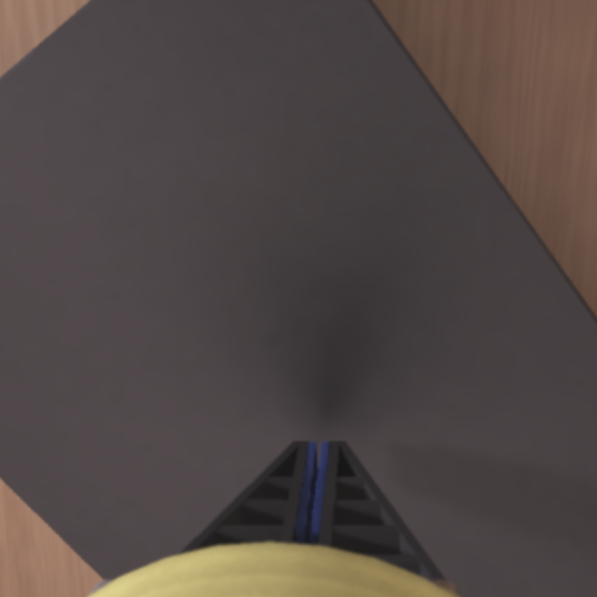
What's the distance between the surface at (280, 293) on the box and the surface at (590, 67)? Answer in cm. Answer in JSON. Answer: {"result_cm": 8.8}
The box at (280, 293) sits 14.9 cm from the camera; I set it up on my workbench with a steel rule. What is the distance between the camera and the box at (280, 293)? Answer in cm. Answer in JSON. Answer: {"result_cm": 14.9}
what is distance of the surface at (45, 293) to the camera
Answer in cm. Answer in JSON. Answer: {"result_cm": 15.3}
